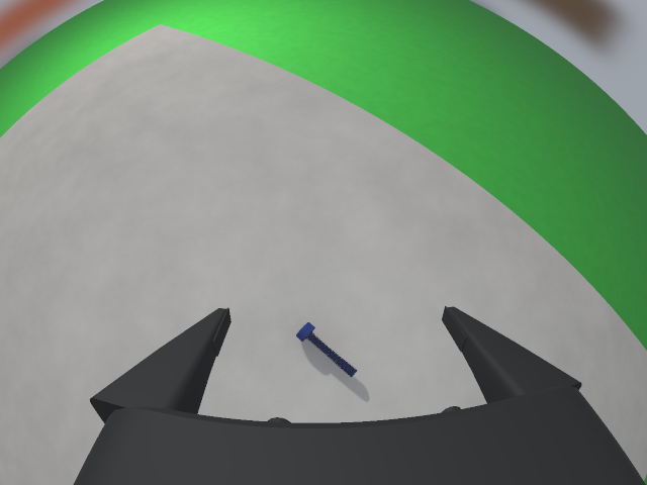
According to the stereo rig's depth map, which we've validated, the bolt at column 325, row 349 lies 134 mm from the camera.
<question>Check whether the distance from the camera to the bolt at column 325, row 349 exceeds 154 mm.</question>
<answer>no</answer>
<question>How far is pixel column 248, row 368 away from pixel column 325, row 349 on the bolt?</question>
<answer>approximately 39 mm</answer>
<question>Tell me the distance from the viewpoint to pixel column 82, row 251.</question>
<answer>approximately 147 mm</answer>
